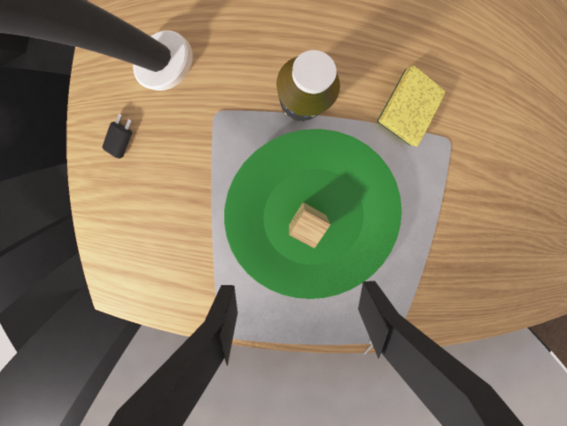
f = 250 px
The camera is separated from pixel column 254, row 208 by 0.35 m.
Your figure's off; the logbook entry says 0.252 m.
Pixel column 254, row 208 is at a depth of 0.252 m.
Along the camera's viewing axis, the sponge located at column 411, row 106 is 0.205 m out.
